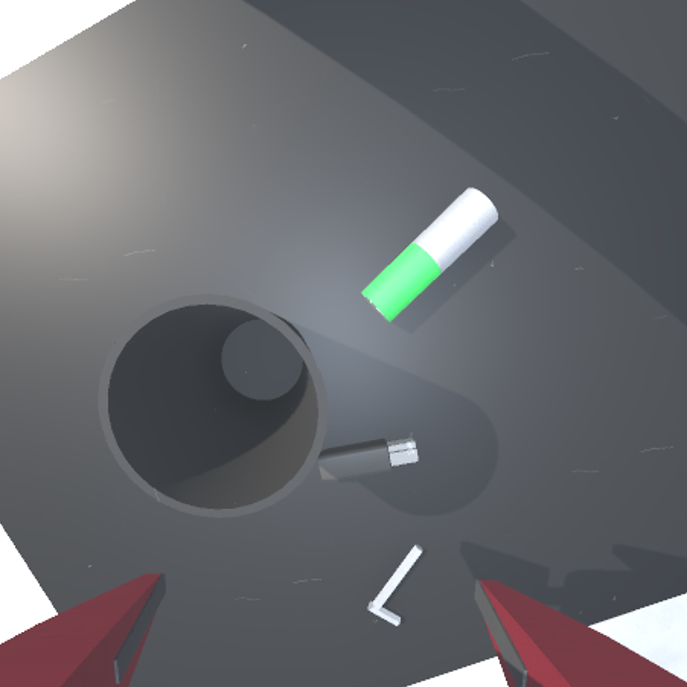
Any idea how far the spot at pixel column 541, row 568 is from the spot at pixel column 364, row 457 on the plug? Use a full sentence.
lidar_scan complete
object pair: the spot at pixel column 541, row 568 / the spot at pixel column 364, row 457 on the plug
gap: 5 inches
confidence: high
Measured in 3D, the distance from the spot at pixel column 364, row 457 on the plug to the spot at pixel column 541, row 568 is 5 inches.

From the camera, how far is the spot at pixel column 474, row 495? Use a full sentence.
Seen from the camera, the spot at pixel column 474, row 495 lies at a depth of 9 inches.

